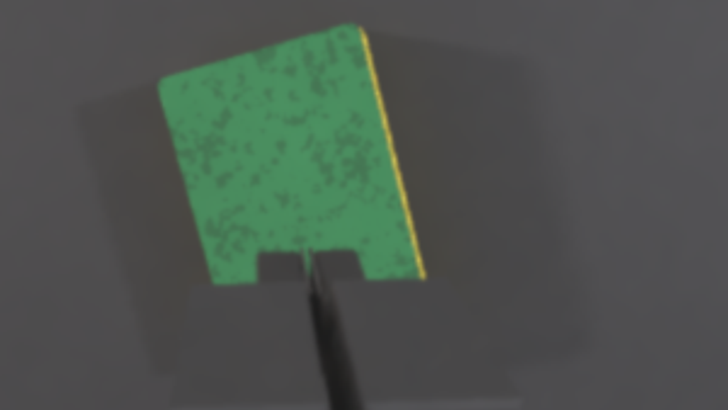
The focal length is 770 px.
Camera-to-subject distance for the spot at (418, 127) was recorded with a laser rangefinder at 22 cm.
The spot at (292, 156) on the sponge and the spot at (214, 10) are 5.2 cm apart.
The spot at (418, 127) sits 22 cm from the camera.
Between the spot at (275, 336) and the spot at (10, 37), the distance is 17.2 cm.
